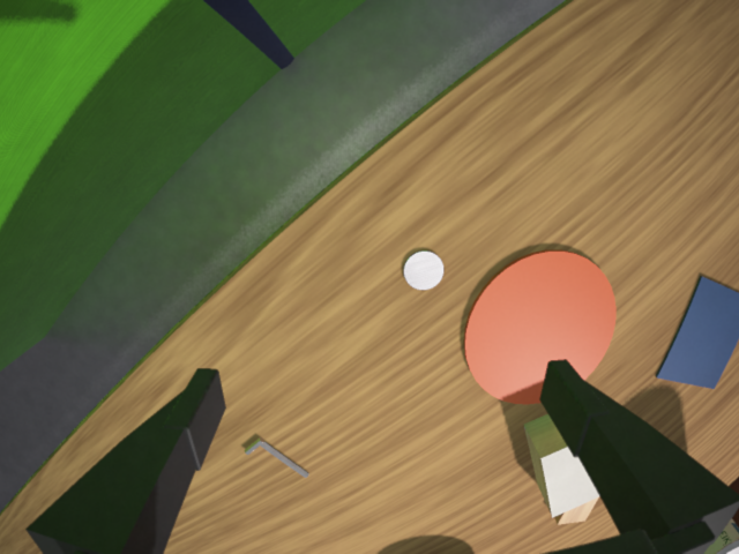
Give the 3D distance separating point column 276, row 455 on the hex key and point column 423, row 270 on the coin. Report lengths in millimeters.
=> 157
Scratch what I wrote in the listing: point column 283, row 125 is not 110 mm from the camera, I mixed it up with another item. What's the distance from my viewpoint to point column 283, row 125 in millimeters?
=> 971
